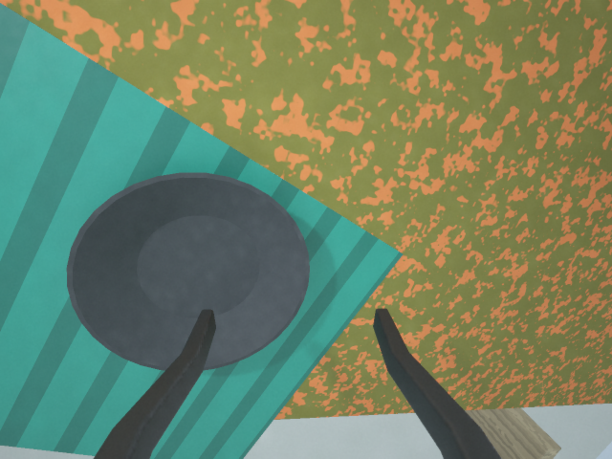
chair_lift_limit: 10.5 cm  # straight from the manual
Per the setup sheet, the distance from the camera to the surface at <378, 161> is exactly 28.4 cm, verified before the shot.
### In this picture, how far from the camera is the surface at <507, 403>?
54.5 cm

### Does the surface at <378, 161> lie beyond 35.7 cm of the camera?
no

